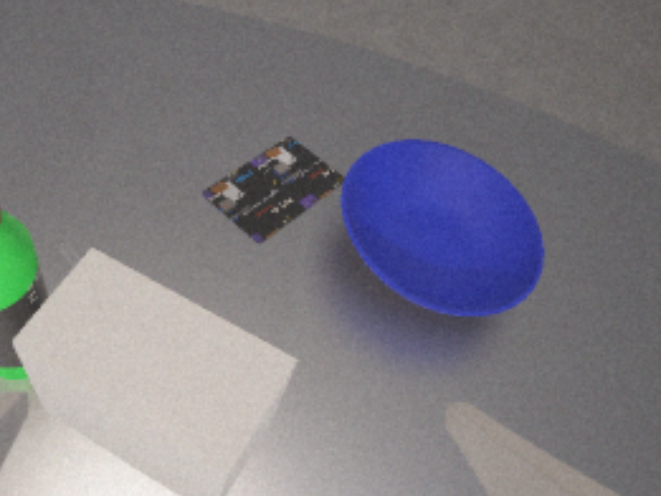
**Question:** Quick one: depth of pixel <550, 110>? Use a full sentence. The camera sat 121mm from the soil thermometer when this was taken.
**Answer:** Measured from the camera, pixel <550, 110> is 2208mm away.

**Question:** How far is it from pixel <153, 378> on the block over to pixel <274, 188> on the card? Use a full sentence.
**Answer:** Measured in 3D, the distance from pixel <153, 378> on the block to pixel <274, 188> on the card is 200mm.

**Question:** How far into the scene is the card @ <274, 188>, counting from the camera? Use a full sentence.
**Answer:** The camera sees the card @ <274, 188> at a depth of 409mm.

